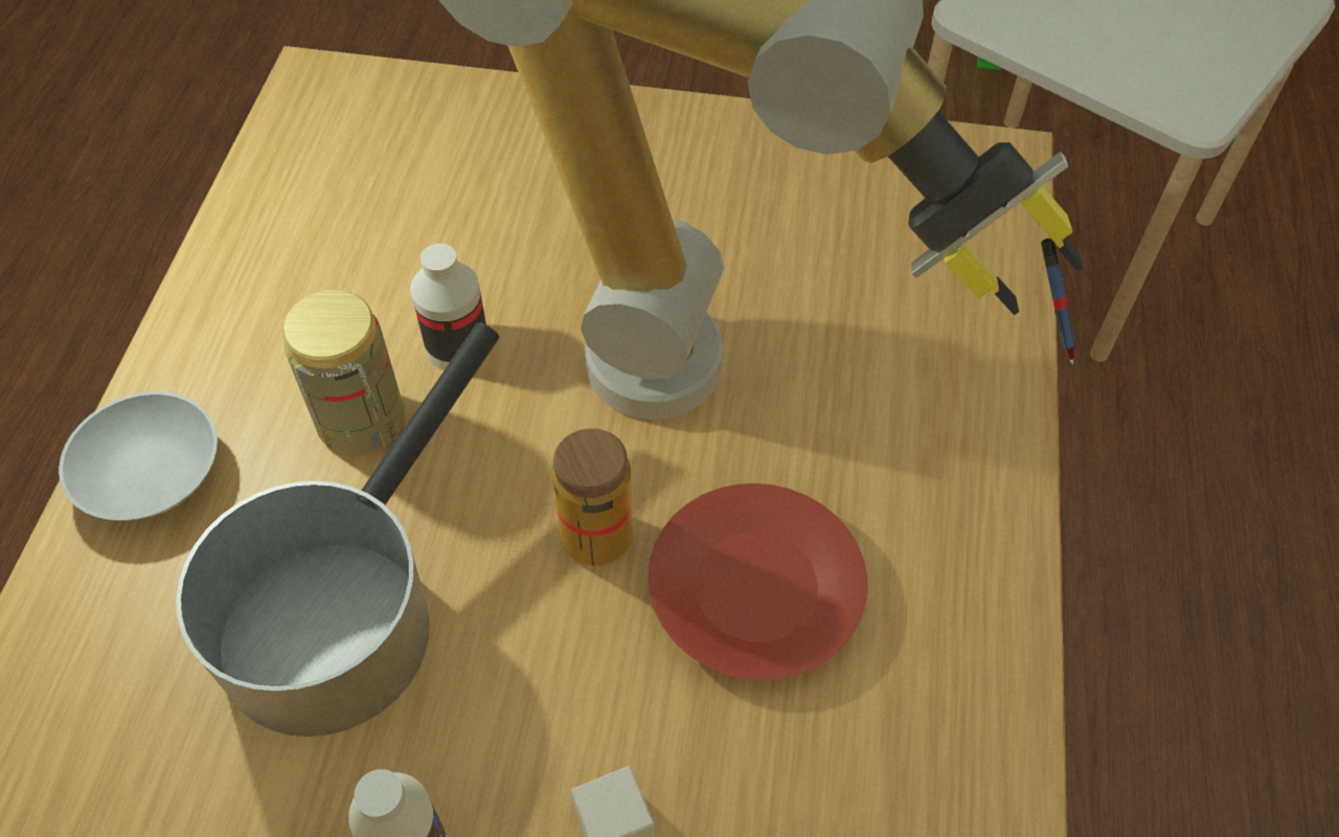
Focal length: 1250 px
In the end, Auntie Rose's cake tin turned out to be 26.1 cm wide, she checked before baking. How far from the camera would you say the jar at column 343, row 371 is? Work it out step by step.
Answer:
True size ≈ 7.3 cm
Edge pixels: (300, 387), (388, 357)
Apparent size = √((388 − 300)² + (387 − 357)²) = 93 px
Depth = focal length × true size / apparent size = 1250 × 7.3 / 93 = 98.1 cm
